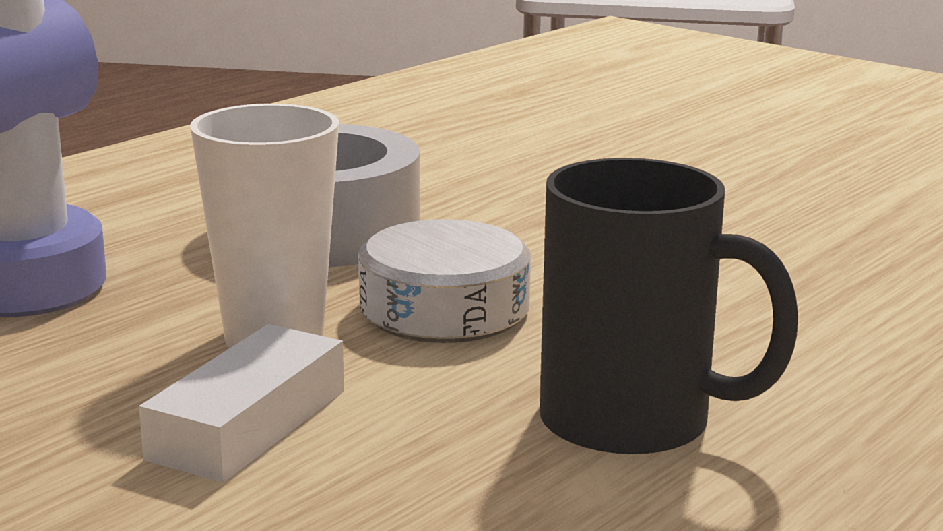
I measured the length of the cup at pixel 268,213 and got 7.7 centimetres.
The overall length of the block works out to 7.1 centimetres.
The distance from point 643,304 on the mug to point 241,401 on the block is 11.7 centimetres.
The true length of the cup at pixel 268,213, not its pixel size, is 7.7 centimetres.
